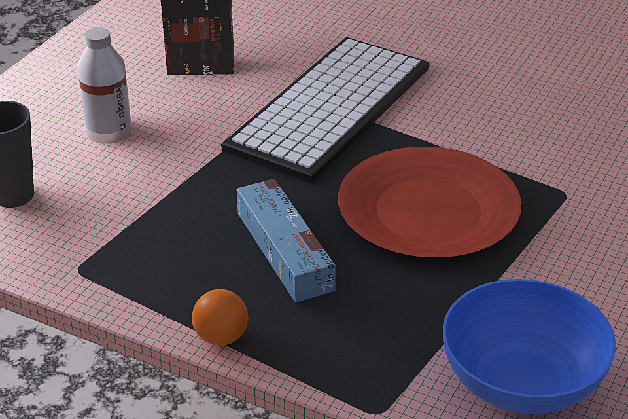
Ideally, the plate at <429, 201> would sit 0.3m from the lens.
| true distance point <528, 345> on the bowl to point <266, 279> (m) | 0.3 |
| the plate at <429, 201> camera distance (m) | 1.5 |
